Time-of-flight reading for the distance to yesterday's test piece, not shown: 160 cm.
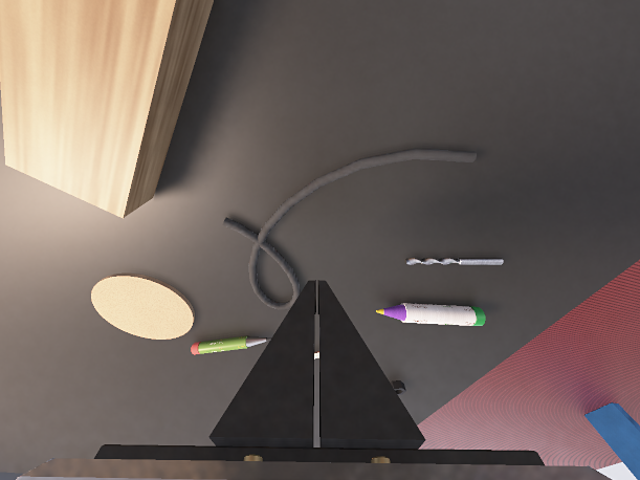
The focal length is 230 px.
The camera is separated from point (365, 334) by 26.1 cm.
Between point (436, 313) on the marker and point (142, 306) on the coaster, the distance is 28.5 cm.
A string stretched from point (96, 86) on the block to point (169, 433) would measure 55.4 cm.
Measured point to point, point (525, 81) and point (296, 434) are 20.3 cm apart.
